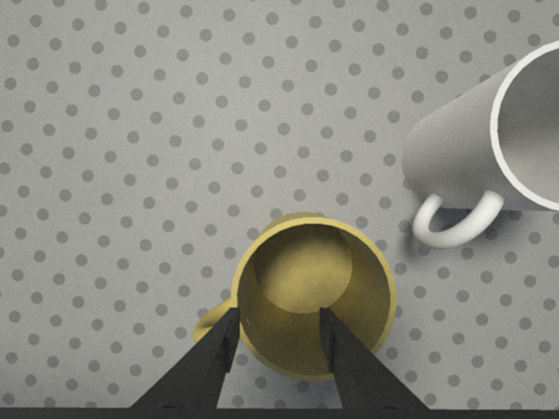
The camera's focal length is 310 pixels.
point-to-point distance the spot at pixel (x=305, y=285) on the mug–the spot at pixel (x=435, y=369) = 12.2 cm.
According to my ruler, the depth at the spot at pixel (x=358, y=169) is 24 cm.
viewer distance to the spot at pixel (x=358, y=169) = 24 cm.
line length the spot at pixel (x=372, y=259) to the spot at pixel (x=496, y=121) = 8.6 cm.
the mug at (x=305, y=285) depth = 23.9 cm.
